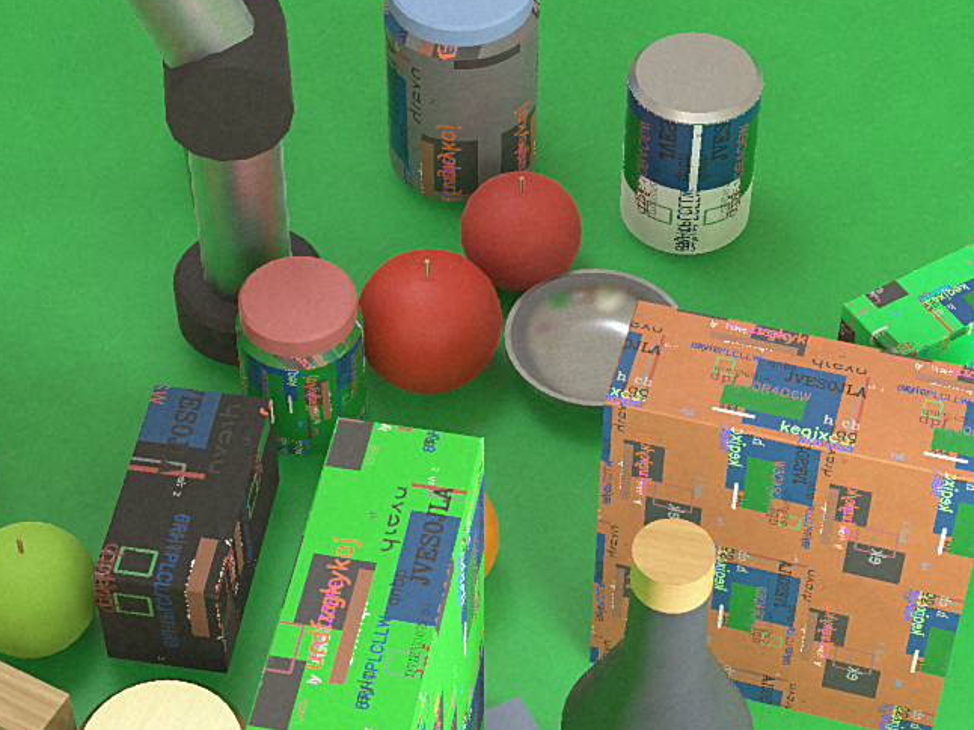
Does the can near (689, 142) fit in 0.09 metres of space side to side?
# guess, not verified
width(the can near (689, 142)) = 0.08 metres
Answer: Yep.
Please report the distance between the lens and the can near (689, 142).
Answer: That's 1.32 metres.
